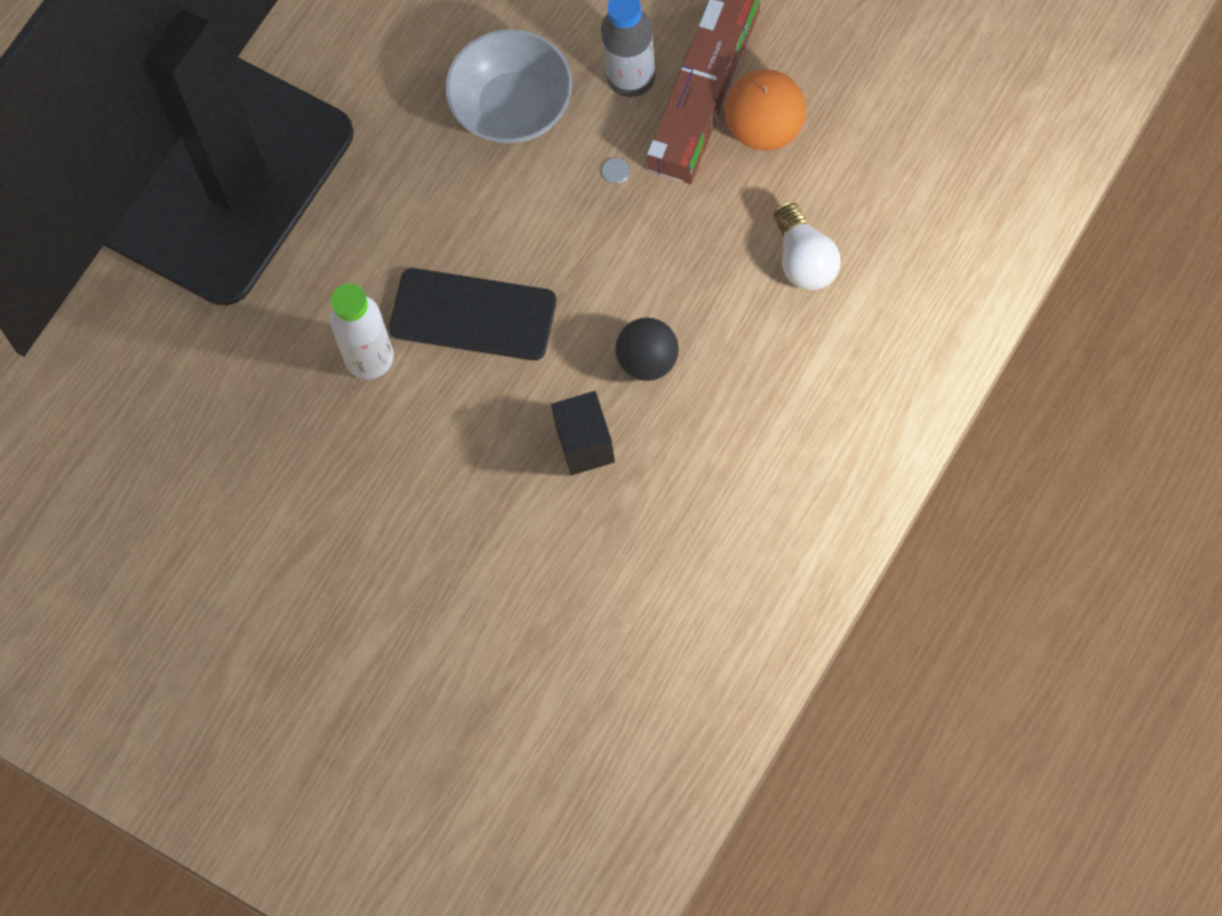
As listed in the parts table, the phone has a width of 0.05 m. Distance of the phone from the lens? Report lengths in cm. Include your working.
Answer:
Real size ≈ 5.0 cm (from the question)
Edges: (467, 348), (478, 279)
Size in pixels = √((478 - 467)² + (348 - 279)²) = 70 px
Focal length ≈ 2760 px
Distance from the camera = focal length · real size / size in pixels = 2760 · 5.0 / 70 = 197.1 cm
